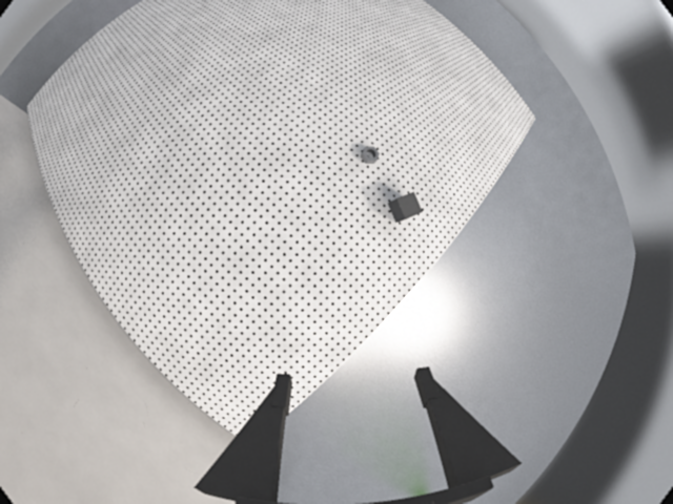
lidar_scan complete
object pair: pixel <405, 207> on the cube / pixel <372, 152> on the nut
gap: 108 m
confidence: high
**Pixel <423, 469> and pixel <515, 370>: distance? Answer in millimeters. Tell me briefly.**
Somewhere around 1048 millimeters.

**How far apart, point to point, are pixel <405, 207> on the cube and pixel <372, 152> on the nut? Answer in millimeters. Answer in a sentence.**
I think there's been a mix-up: it looks like 108 millimeters, not 108 m.

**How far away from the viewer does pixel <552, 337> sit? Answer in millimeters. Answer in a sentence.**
That's 1640 millimeters.

